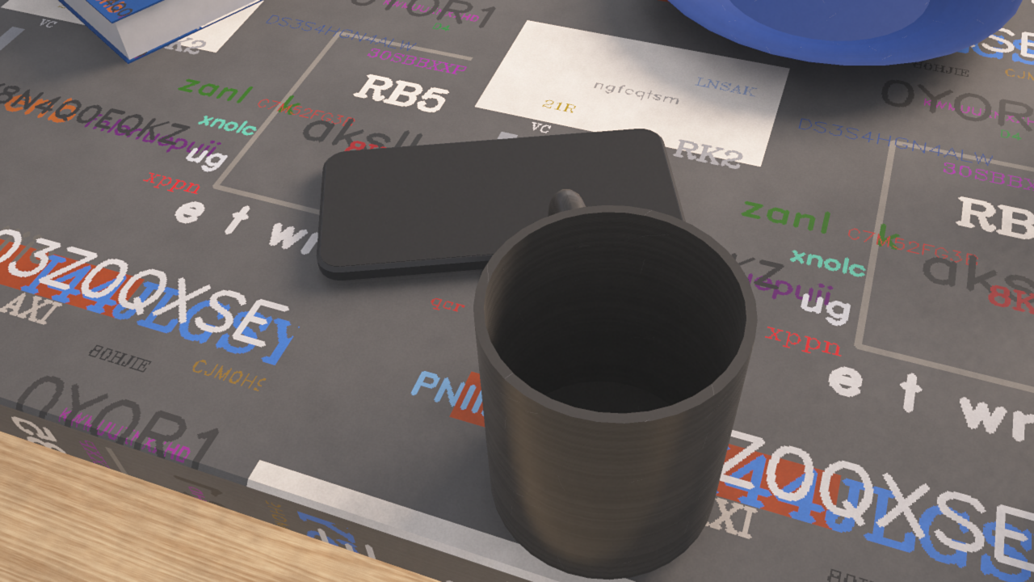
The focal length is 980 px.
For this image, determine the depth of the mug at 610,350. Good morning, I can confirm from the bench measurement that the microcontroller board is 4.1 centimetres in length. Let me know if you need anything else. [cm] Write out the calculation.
Real size ~ 12.0 cm
Opposite edges: (552, 566), (641, 208)
Size in pixels = sqrt((641 - 552)**2 + (566 - 208)**2) = 369 px
Distance = focal length * real size / size in pixels = 980 * 12.0 / 369 = 31.9 cm
